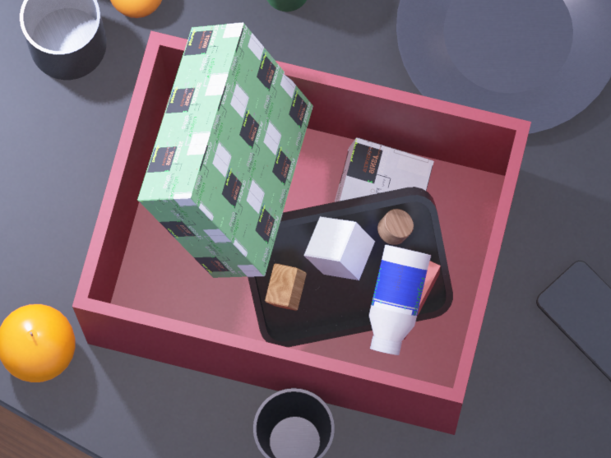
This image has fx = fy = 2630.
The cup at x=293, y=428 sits 9 ft from the camera.
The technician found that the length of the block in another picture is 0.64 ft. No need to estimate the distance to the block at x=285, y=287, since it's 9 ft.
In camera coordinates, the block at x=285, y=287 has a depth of 9 ft.
